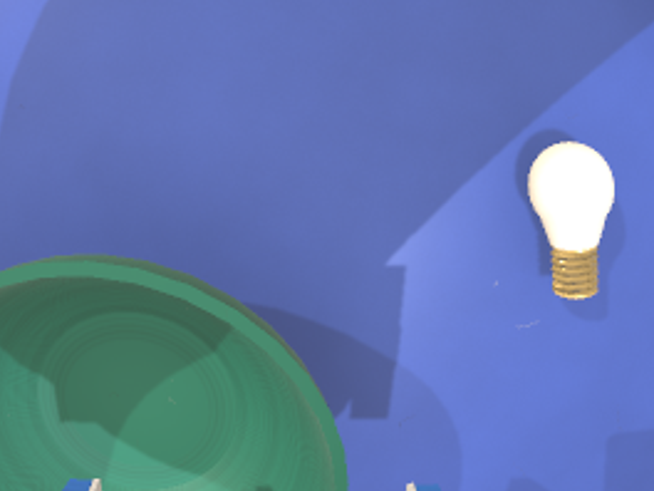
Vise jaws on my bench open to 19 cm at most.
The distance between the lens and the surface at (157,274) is 9.8 cm.
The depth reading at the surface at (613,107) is 14.9 cm.
